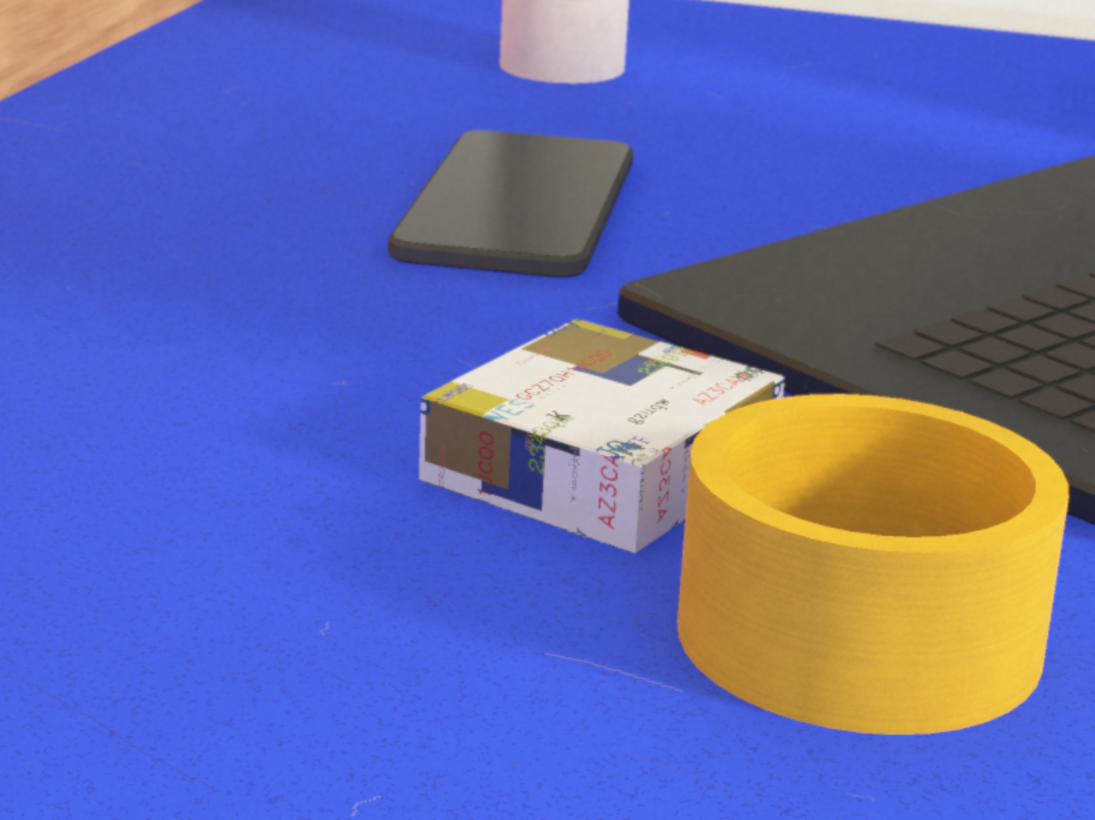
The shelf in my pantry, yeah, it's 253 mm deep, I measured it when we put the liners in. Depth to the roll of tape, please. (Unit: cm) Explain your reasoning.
Physical size ≈ 8.9 cm
Edge pixels: (684, 537), (1054, 590)
Apparent size = √((1054 - 684)² + (590 - 537)²) = 374 px
Focal length ≈ 2240 px
Depth = focal length × physical size / apparent size = 2240 × 8.9 / 374 = 53.3 cm
